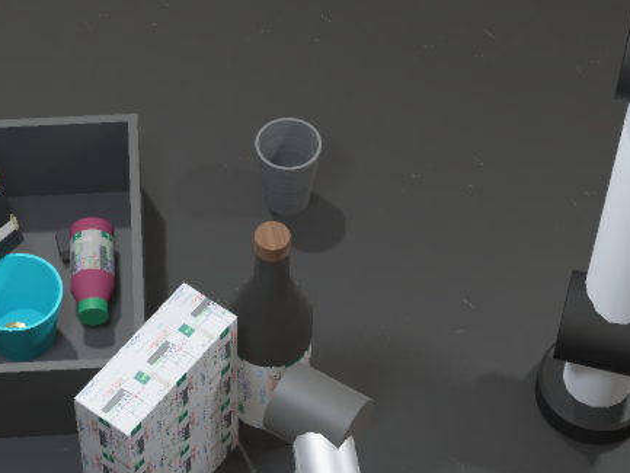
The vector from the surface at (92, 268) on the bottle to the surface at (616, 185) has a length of 1.8 ft.
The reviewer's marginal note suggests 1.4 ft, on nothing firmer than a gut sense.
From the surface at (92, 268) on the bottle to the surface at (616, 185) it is 1.8 ft.
